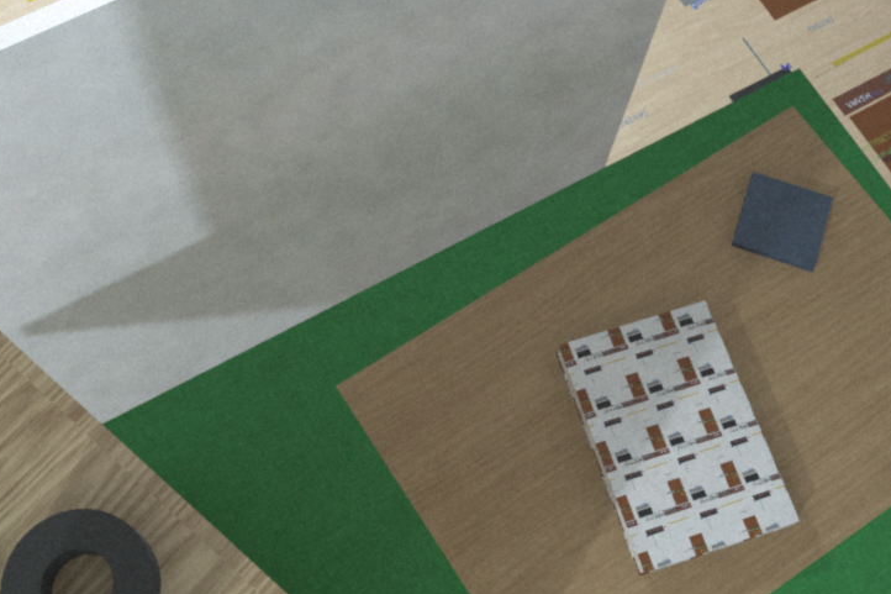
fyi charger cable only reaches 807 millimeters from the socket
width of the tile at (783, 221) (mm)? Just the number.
87
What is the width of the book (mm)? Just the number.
161
